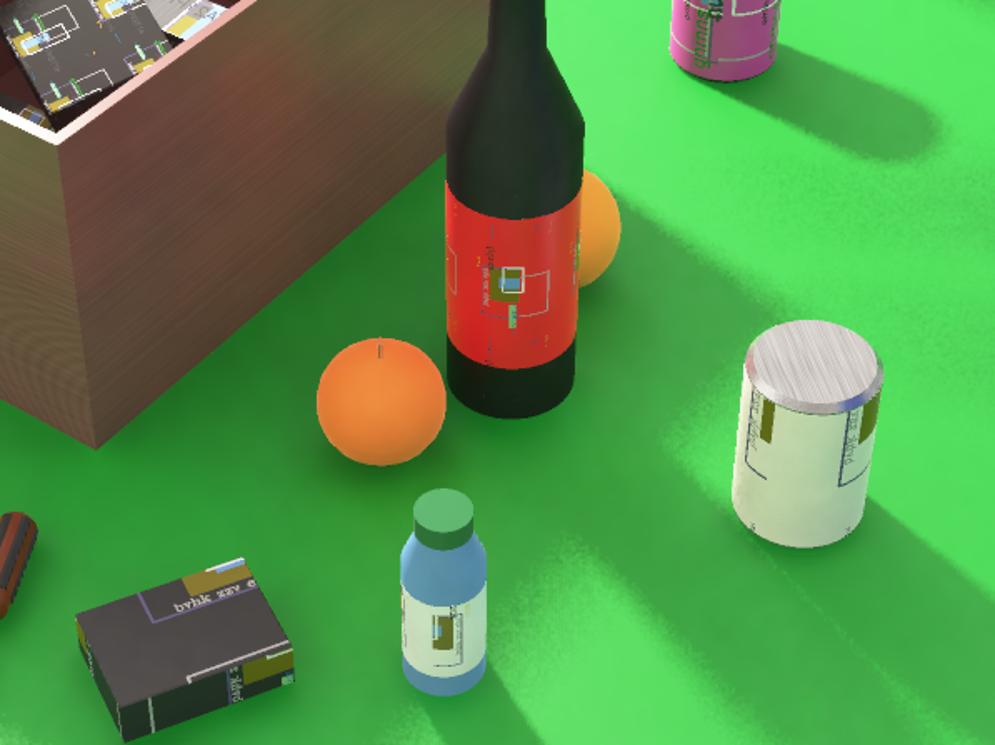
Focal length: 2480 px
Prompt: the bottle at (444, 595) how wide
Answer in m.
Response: 0.04

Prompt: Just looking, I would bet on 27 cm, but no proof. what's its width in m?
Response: 0.04

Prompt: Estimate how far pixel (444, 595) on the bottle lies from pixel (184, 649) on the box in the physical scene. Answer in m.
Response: 0.14

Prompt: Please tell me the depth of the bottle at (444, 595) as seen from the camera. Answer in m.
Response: 1.24

